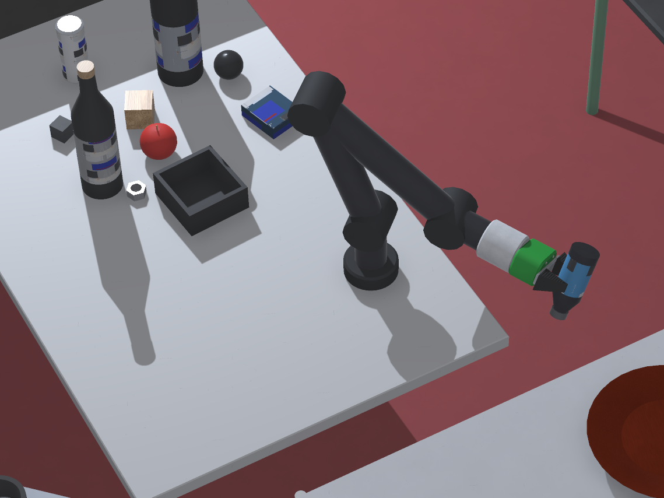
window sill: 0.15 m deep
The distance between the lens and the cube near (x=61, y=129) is 4.22 m.
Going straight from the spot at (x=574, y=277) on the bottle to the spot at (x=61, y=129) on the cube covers 1.03 m.
